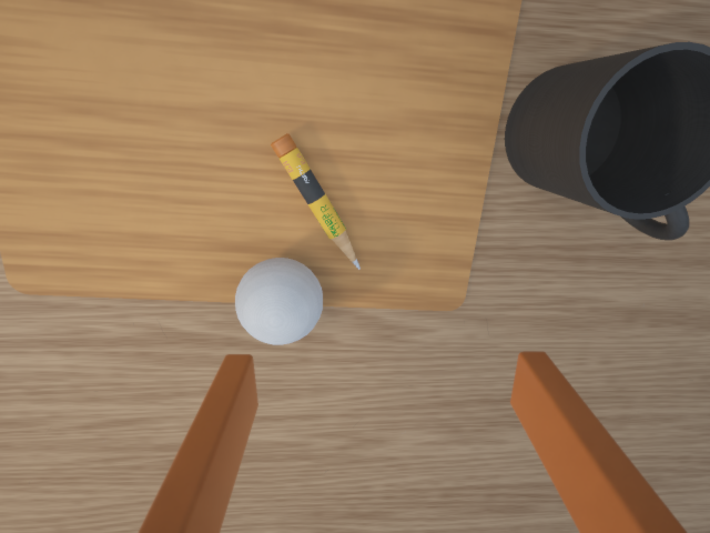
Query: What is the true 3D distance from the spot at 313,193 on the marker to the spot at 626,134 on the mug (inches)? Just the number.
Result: 8.1
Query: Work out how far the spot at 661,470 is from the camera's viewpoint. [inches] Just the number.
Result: 15.4
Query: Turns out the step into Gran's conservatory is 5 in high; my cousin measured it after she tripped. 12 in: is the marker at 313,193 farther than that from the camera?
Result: no
